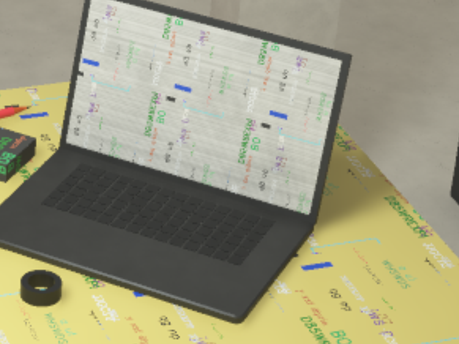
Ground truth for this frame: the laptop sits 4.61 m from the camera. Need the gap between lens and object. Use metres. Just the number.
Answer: 4.61
